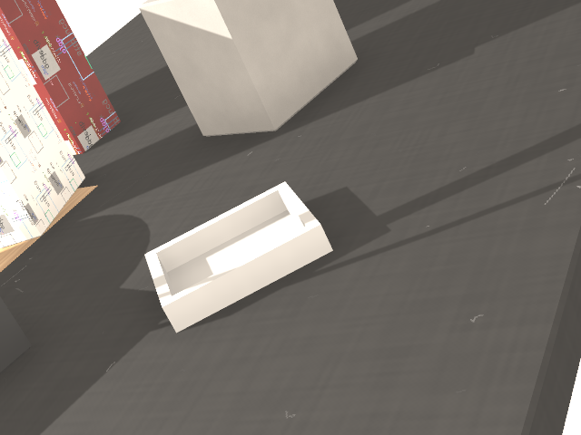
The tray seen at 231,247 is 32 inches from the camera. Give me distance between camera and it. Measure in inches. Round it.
32 inches.
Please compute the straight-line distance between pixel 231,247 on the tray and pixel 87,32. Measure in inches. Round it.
205 inches.
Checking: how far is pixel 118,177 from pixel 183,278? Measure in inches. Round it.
13 inches.
